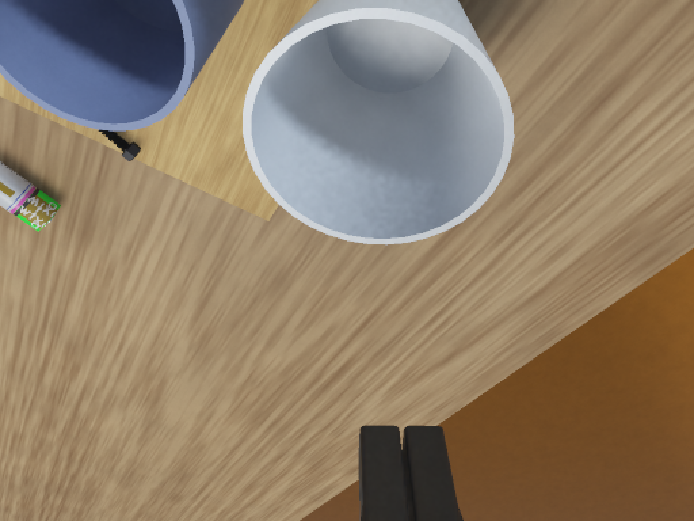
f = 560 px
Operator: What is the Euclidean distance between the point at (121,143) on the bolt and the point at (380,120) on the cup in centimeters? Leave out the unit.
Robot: 14.7
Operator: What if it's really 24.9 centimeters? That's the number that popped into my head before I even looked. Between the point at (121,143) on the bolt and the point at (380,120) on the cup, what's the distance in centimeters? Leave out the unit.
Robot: 14.7
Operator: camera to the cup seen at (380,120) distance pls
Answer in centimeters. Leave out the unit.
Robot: 26.2
